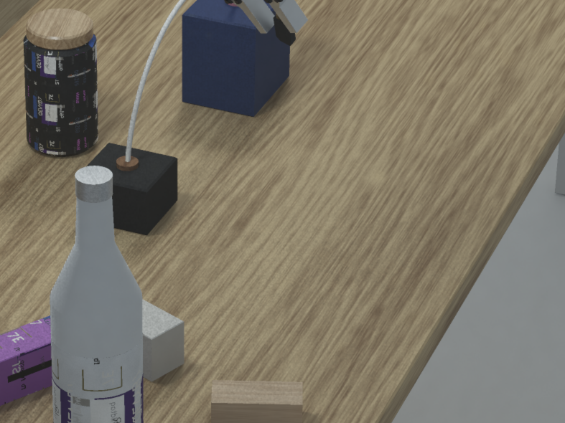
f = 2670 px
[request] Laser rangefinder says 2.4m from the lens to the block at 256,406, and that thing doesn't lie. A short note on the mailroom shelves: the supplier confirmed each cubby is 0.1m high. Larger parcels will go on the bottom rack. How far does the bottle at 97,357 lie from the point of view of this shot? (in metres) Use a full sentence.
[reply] The range from the camera to the bottle at 97,357 is 2.24m.
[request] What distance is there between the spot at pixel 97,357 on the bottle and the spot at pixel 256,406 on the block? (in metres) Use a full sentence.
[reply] A straight line from the spot at pixel 97,357 on the bottle to the spot at pixel 256,406 on the block would be 0.22m long.
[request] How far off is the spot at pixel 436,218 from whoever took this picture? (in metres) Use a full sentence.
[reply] The camera sees the spot at pixel 436,218 at a depth of 2.75m.
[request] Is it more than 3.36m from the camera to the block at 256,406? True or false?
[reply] False
